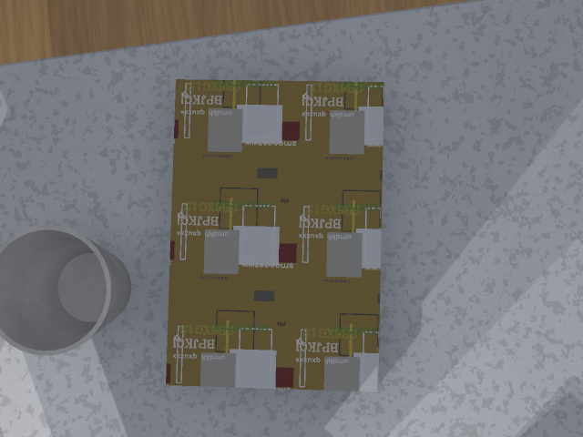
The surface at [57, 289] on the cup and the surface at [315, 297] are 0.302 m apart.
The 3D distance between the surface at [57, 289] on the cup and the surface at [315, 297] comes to 0.302 m.
